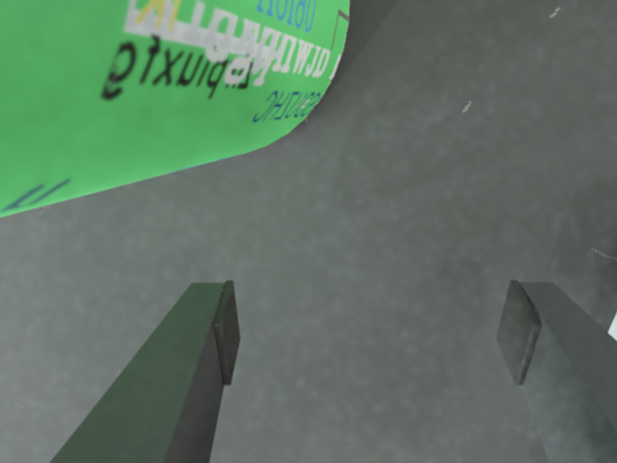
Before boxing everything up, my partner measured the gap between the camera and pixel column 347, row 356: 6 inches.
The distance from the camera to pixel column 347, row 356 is 6 inches.
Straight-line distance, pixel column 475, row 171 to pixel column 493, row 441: 3 inches.
